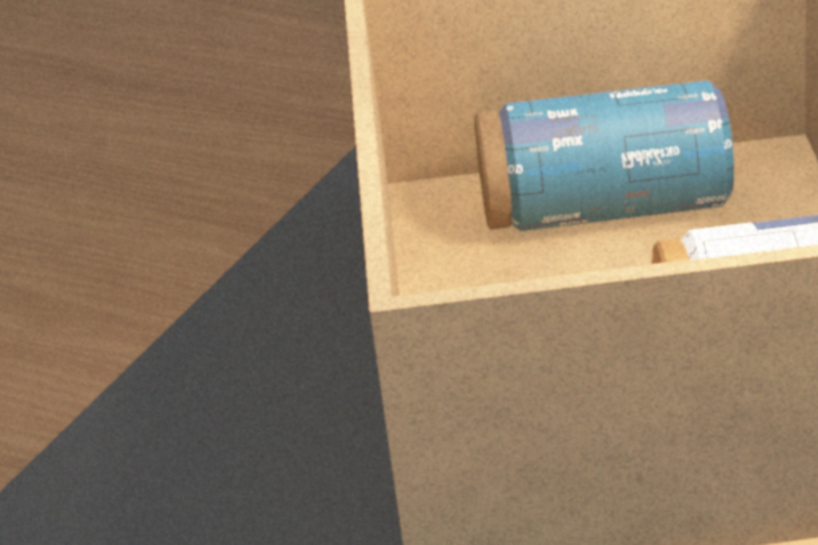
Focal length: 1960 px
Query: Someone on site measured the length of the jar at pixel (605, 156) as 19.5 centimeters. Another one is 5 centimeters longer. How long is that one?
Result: 24.5 centimeters
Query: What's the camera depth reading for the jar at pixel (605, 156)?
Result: 150.4 centimeters
